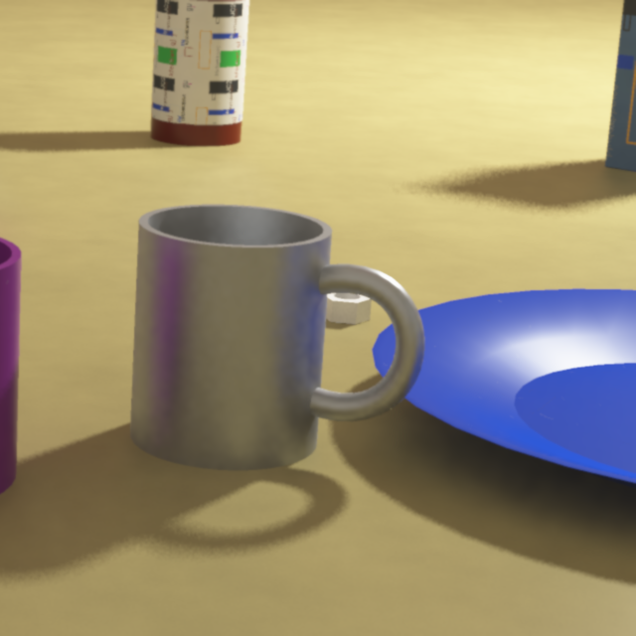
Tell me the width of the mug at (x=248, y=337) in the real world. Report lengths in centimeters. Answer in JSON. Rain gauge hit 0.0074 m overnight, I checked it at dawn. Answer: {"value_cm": 9.9}
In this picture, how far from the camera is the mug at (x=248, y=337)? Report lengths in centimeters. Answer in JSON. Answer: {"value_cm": 58.6}
